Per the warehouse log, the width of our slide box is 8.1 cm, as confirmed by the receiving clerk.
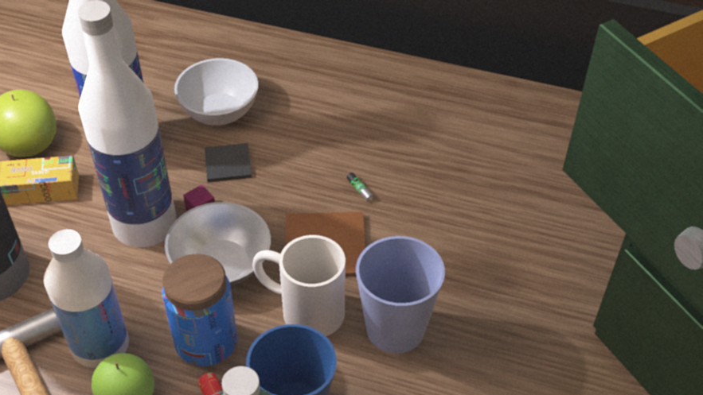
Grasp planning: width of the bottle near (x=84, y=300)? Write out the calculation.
Depth: about 98.7 cm
Edges: (53, 308), (113, 286)
Span in the image = sqrt((113 - 53)^2 + (308 - 286)^2) = 64 px
Focal length: about 1010 px
Actual span = depth * span in the image / focal length = 98.7 * 64 / 1010 = 6.3 cm
